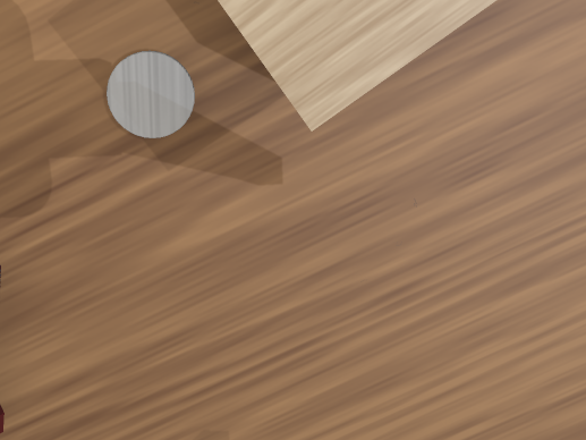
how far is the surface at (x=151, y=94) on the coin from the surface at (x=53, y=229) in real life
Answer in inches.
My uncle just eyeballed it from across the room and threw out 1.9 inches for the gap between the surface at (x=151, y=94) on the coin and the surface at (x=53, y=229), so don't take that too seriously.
2 inches
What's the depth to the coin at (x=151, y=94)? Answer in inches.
8 inches
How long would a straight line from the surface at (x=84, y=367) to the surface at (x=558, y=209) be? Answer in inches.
6 inches
